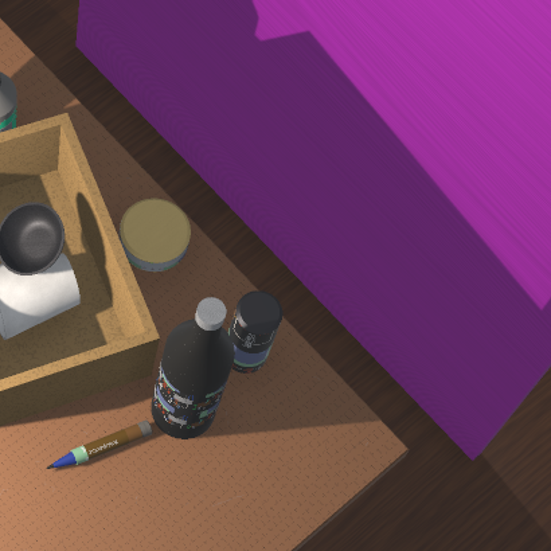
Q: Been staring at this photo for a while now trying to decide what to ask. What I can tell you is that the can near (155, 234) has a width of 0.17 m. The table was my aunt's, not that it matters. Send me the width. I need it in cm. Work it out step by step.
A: True size ≈ 17.0 cm (as stated)
No estimate is needed, so the answer is 17.0 cm.
